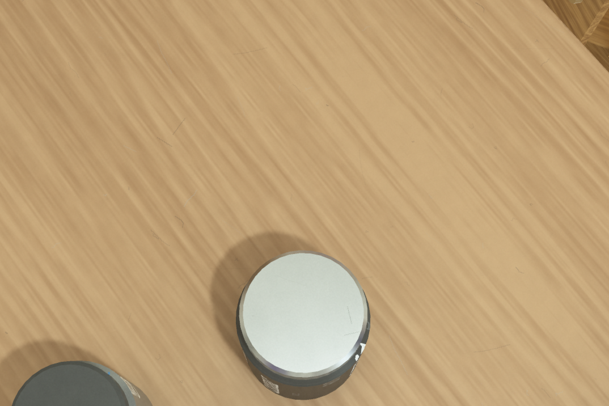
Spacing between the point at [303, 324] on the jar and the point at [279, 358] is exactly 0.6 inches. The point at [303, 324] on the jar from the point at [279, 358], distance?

0.6 inches

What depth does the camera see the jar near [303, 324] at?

Roughly 14 inches

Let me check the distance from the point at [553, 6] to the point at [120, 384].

Roughly 28.3 inches

